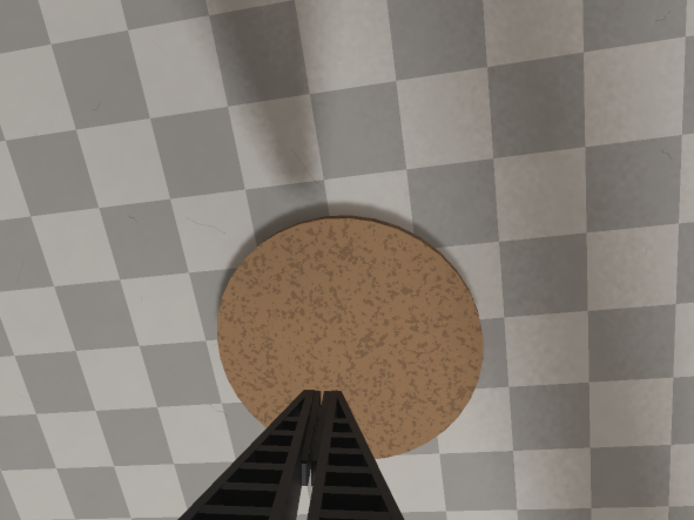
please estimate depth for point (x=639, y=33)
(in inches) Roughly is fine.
Close to 6 inches.
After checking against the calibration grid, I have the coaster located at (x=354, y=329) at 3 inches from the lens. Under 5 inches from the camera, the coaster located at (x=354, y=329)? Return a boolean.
True
